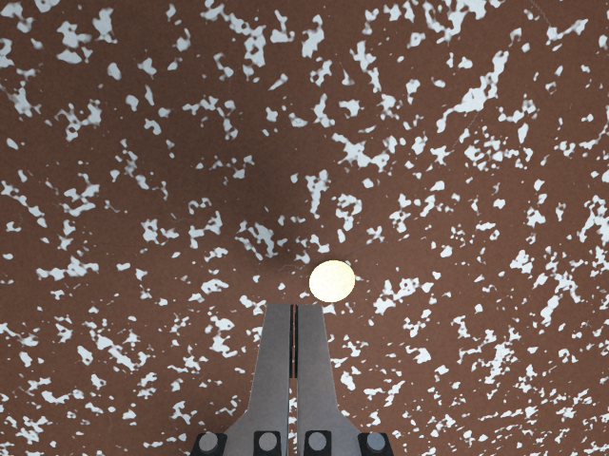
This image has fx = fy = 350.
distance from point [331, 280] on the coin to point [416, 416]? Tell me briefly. The distance is about 10.6 cm.
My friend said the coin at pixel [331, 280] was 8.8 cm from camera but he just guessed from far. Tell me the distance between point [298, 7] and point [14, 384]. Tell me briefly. Around 21.5 cm, point to point.
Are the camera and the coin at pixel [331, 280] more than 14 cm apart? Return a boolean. true
